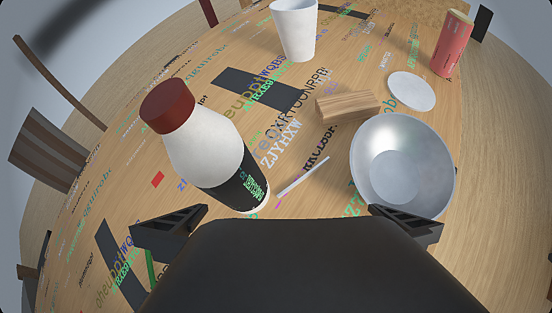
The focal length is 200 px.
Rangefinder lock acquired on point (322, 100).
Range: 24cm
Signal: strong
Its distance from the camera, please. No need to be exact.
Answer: In camera coordinates, point (322, 100) has a depth of 24cm.
